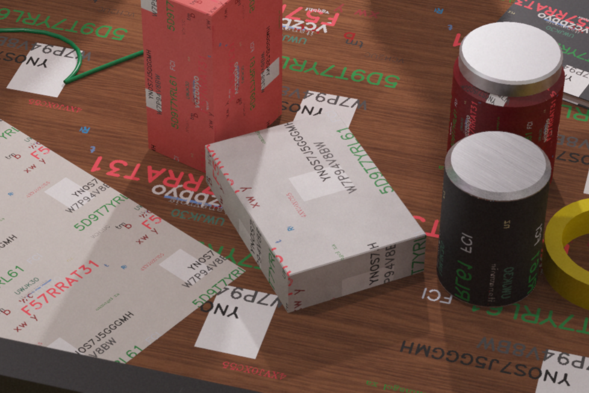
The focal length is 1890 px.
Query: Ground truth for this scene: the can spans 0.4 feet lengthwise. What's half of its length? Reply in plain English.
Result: Going by the figure you gave, it's 0.2 feet.
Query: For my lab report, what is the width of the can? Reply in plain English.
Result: 0.2 feet
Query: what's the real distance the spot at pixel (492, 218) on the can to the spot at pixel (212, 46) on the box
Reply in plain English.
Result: It comes to 0.8 feet.
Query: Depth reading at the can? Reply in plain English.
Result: 4.1 feet.
